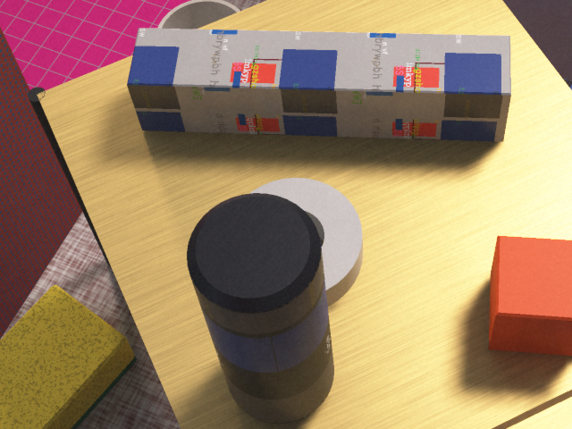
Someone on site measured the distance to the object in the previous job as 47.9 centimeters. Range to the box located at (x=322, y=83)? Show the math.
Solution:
True size: about 5.7 cm
Edges: (317, 135), (320, 31)
Size in the image = sqrt((320 - 317)^2 + (135 - 31)^2) = 104 px
Focal length: about 1090 px
Depth = focal length * true size / size in the image = 1090 * 5.7 / 104 = 59.7 cm
